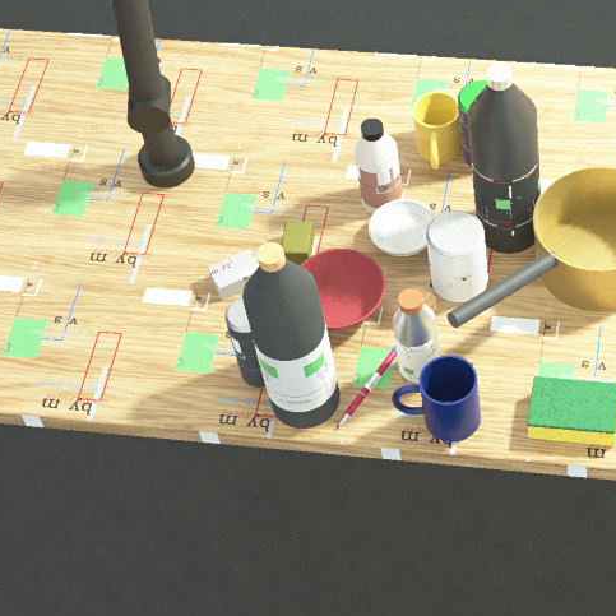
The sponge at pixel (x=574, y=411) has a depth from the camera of 226 cm.
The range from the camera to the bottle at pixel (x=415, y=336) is 224 cm.
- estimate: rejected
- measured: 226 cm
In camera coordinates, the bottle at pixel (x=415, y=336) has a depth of 226 cm.
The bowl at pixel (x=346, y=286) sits 245 cm from the camera.
